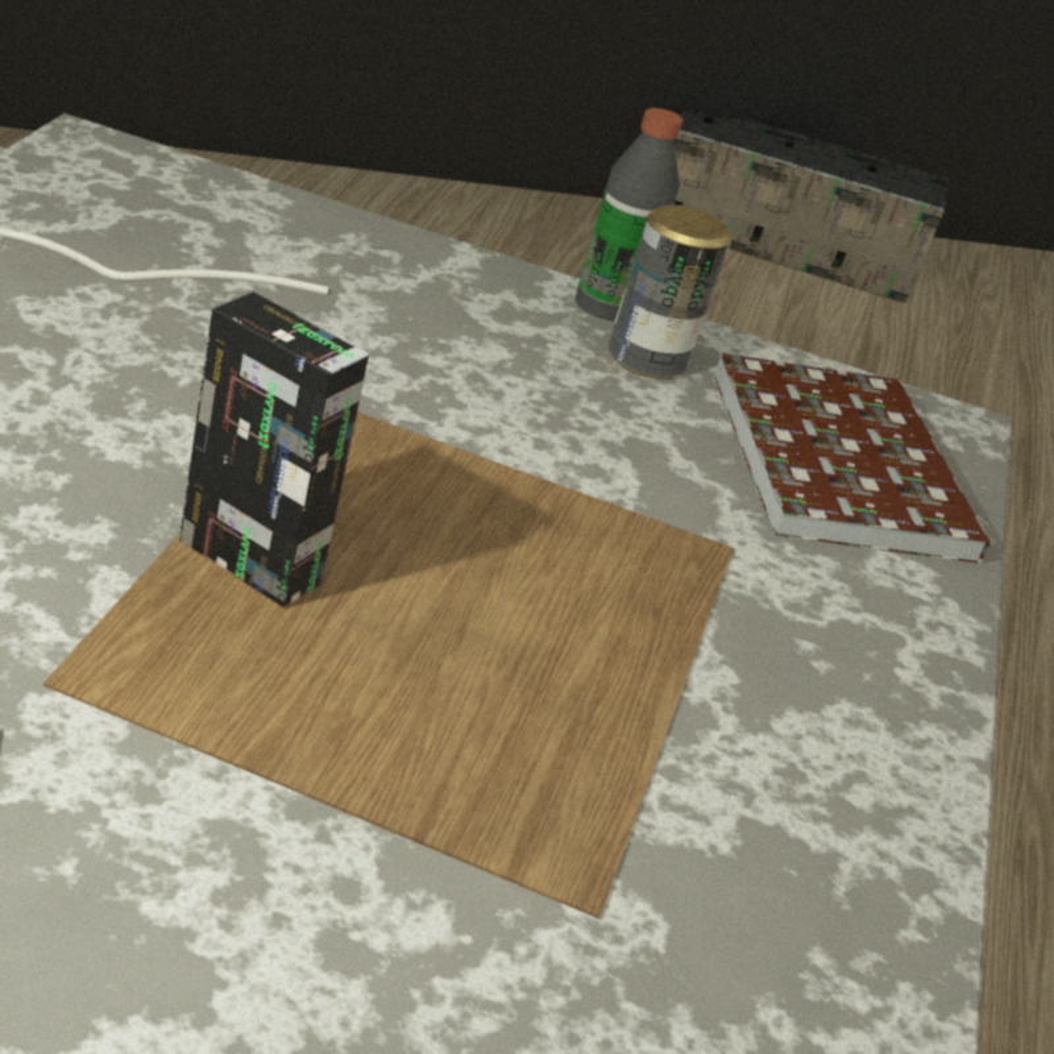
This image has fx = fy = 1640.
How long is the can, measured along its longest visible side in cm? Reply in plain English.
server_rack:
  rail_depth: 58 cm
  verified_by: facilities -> Along its longest axis, the can measures 13 cm.
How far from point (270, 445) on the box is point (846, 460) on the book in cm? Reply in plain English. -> Between point (846, 460) on the book and point (270, 445) on the box, the distance is 49 cm.
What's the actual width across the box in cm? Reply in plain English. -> The span of the box from edge to edge is 9 cm.
